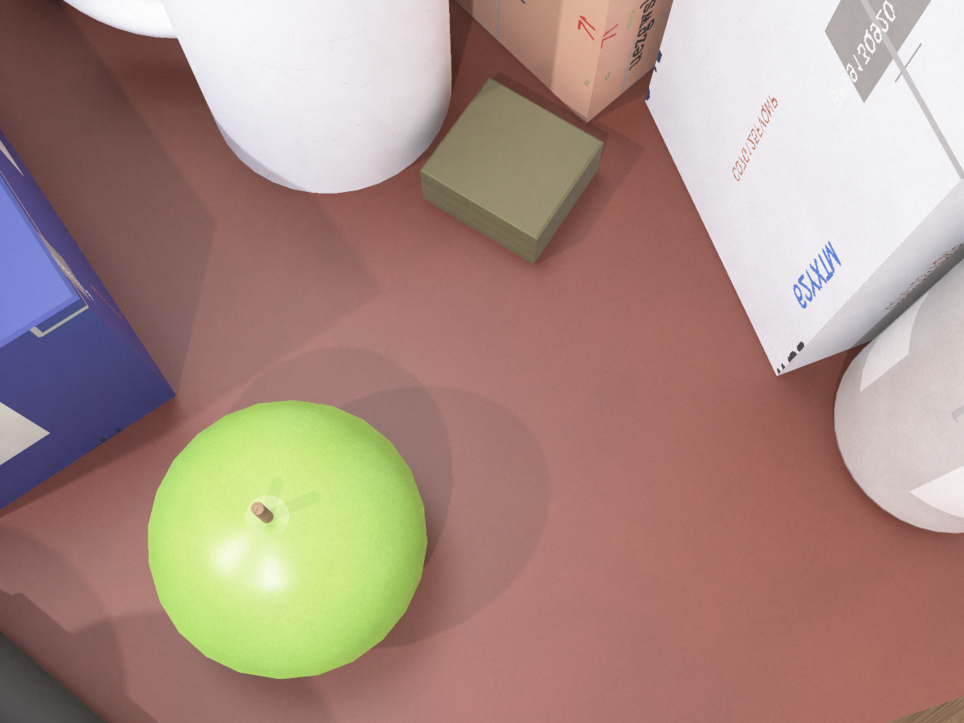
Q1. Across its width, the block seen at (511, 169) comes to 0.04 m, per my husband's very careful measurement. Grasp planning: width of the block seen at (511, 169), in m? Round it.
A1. 0.04 m

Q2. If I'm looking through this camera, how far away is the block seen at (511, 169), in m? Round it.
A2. 0.3 m

